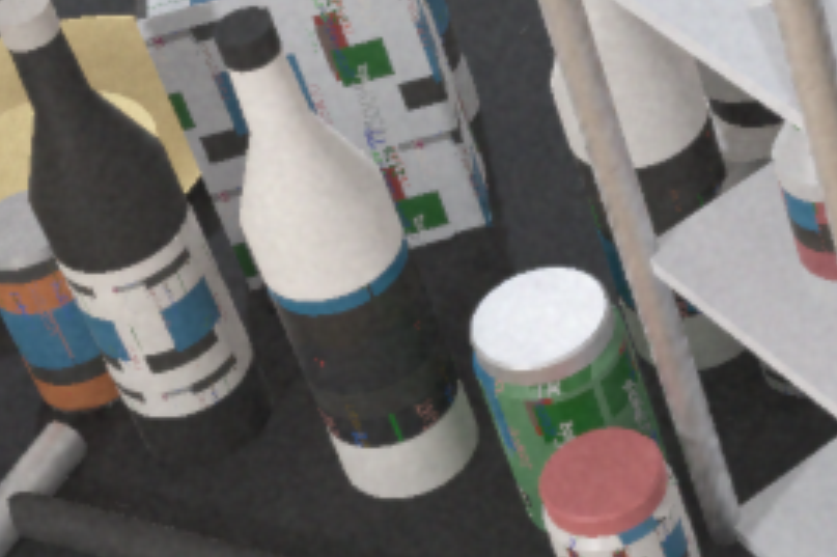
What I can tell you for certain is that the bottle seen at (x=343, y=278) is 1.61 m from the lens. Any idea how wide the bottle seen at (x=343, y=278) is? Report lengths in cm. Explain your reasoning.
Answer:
Distance from the camera = 161.0 cm, as given
Edge pixels: (264, 276), (401, 224)
Span in the image = √((401 - 264)² + (276 - 224)²) = 147 px
Focal length ≈ 3150 px
Real span = distance from the camera · span in the image / focal length = 161.0 · 147 / 3150 = 7.5 cm
